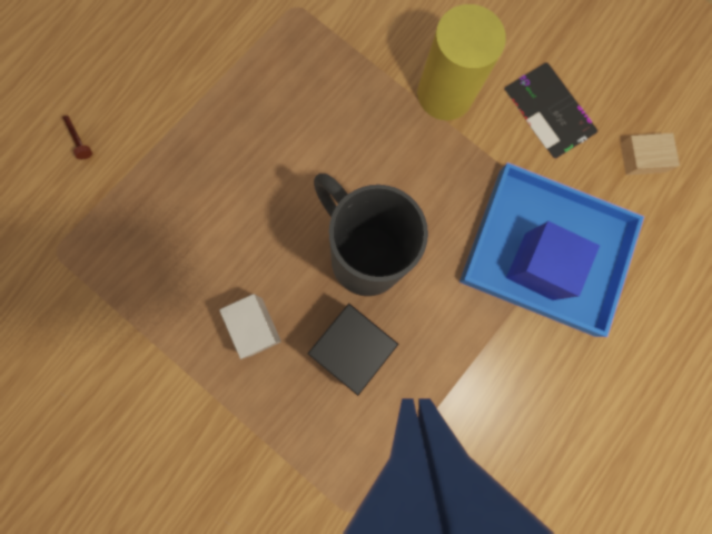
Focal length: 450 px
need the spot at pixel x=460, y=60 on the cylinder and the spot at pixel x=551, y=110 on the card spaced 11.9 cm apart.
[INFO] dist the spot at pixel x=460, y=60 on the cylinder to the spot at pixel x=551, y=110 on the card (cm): 14.2
